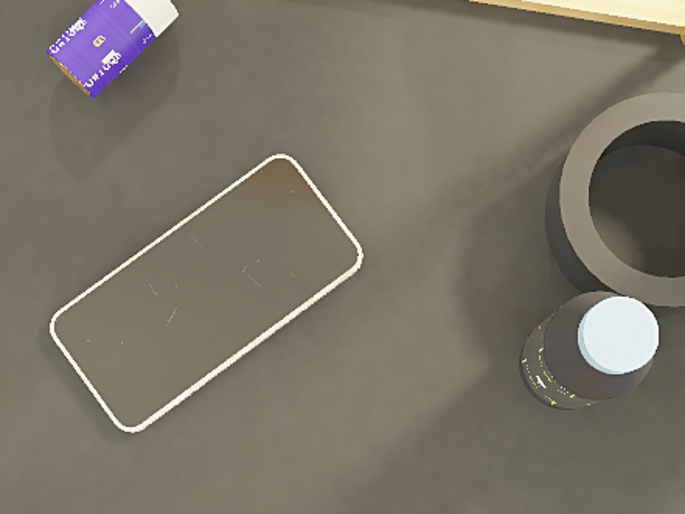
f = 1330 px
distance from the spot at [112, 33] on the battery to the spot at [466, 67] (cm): 18
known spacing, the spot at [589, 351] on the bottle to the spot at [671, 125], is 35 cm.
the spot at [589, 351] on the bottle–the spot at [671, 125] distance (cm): 35
